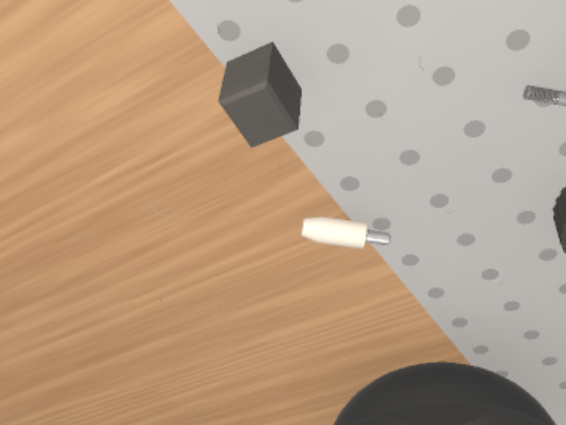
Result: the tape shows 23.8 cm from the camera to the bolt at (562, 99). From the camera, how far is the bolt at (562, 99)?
That's 23.8 cm.
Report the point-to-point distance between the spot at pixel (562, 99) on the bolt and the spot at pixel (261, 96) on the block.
Straight line: 10.3 cm.
